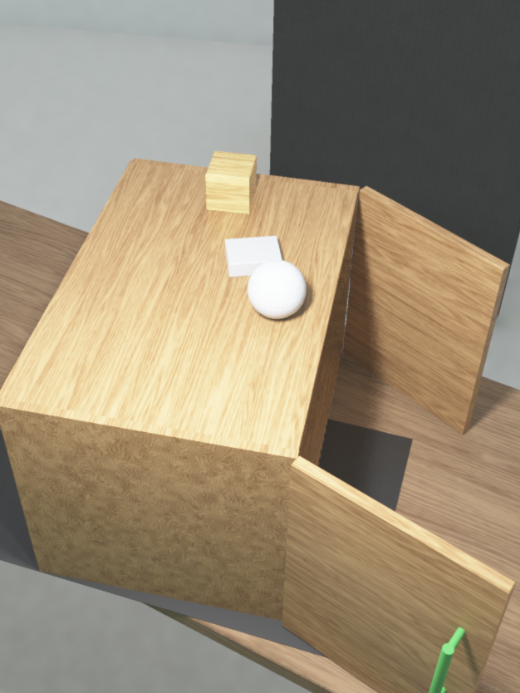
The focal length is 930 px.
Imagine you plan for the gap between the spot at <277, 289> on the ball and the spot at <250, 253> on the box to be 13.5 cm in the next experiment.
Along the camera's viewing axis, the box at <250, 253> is 111.9 cm out.
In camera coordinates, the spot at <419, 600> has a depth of 91.4 cm.
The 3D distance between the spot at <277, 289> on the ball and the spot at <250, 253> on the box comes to 11.5 cm.
